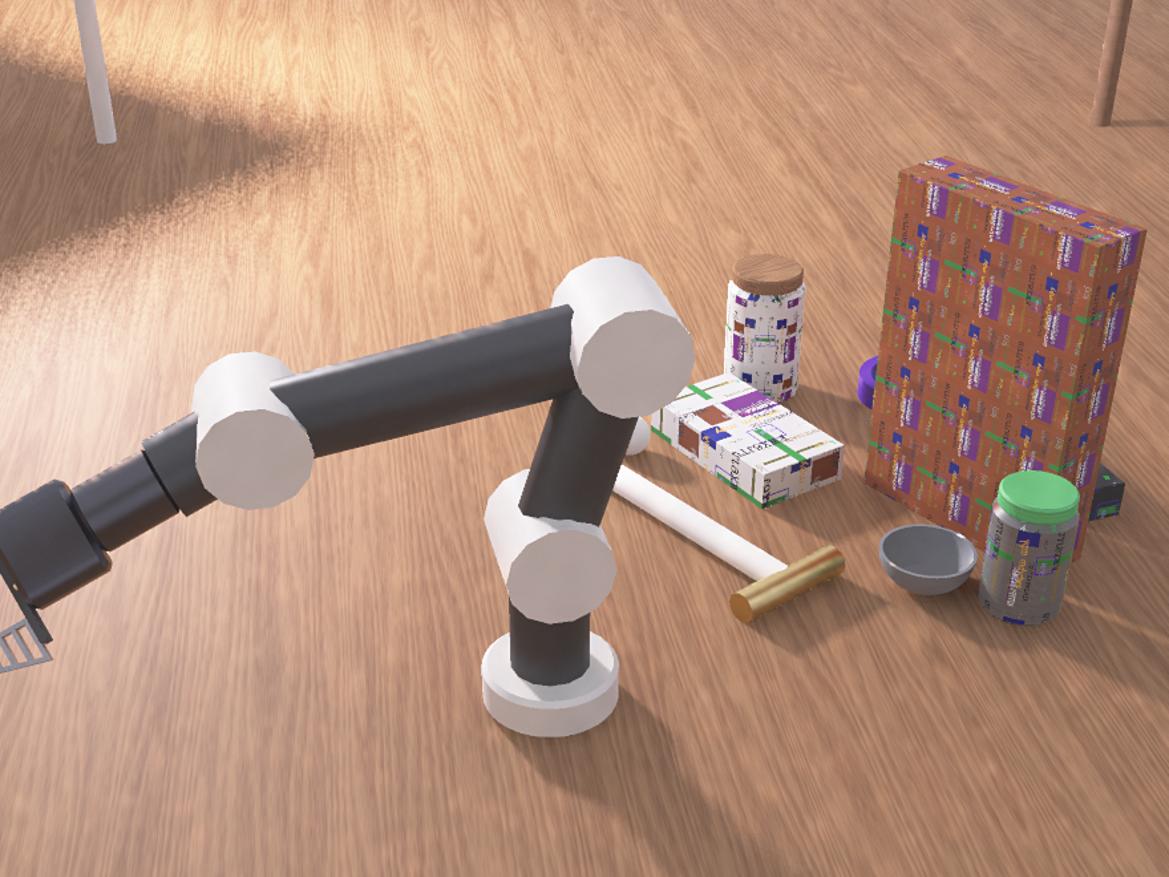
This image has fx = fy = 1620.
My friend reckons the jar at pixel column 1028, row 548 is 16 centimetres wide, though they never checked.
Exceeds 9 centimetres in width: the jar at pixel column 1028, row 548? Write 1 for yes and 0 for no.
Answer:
0
